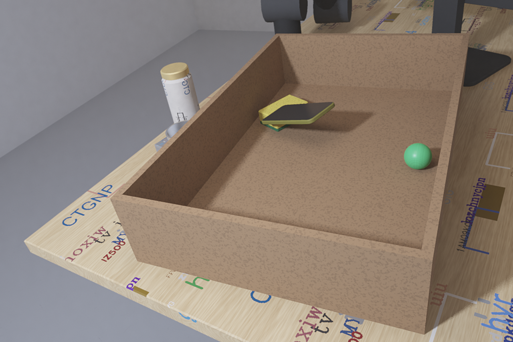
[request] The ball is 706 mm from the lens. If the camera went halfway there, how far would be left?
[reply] 353 mm
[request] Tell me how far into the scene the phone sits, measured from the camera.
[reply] about 810 mm
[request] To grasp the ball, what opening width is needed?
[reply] about 41 mm
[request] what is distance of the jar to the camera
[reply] about 886 mm
